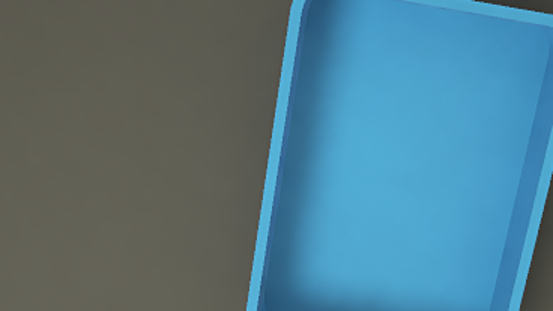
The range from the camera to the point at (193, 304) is 15.2 inches.
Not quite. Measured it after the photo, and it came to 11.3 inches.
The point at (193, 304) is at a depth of 11.3 inches.
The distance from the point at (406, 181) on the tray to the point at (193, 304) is 4 inches.
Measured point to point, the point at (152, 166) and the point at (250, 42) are 2.4 inches apart.
